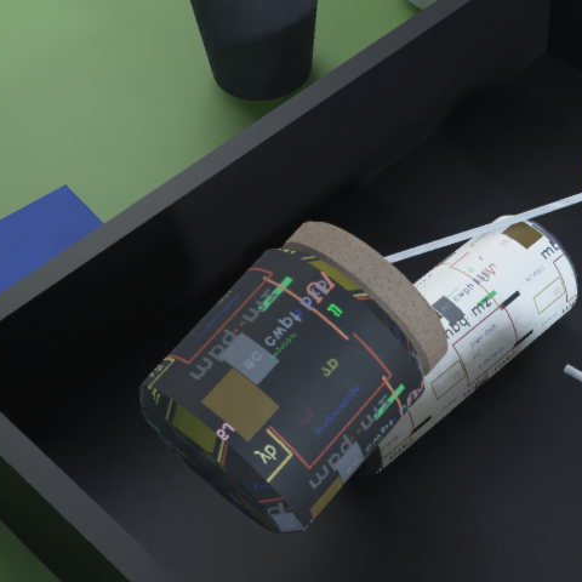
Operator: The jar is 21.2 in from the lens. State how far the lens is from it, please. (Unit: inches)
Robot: 21.2 in
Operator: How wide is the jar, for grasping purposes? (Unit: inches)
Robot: 4.3 in
